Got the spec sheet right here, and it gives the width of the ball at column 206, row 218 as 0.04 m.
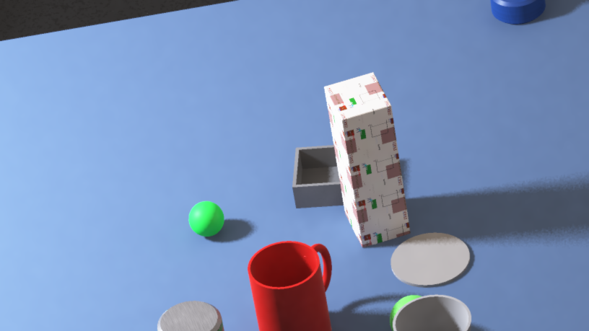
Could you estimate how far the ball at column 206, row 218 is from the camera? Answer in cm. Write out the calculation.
True size ≈ 4.0 cm (as stated)
Edges: (189, 218), (224, 218)
Apparent size = 224 - 189 = 35 px
Focal length ≈ 3440 px
Depth = focal length * true size / apparent size = 3440 * 4.0 / 35 = 393.1 cm
